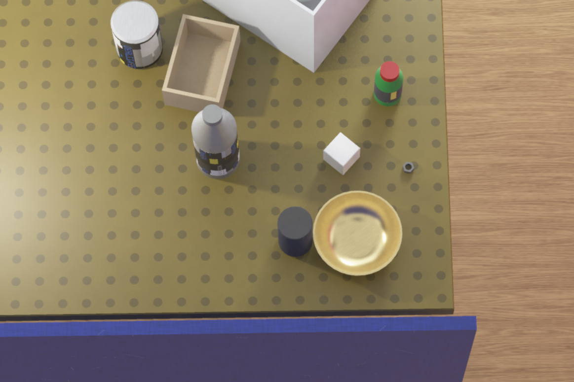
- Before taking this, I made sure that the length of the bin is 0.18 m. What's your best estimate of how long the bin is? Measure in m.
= 0.18
